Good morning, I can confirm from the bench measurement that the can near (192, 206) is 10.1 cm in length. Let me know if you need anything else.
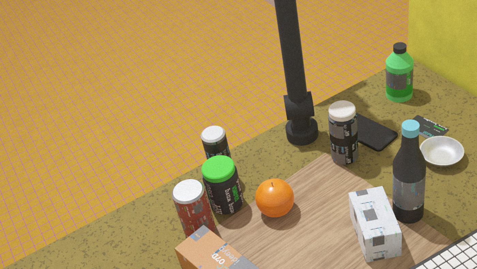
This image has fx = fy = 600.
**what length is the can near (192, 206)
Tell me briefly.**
Using the given value, 10.1 cm.

